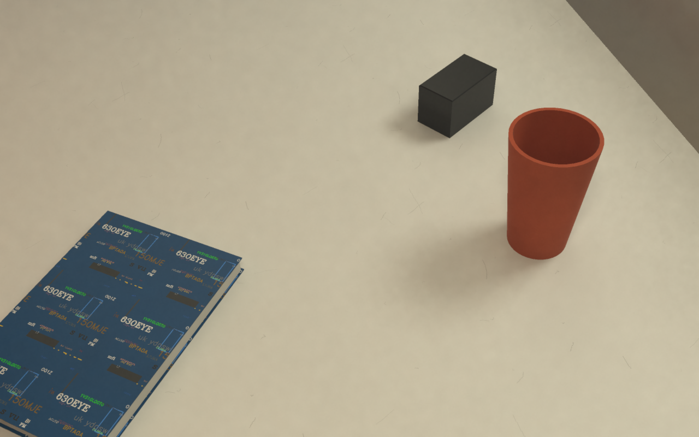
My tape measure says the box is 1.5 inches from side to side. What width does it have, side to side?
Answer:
1.5 inches
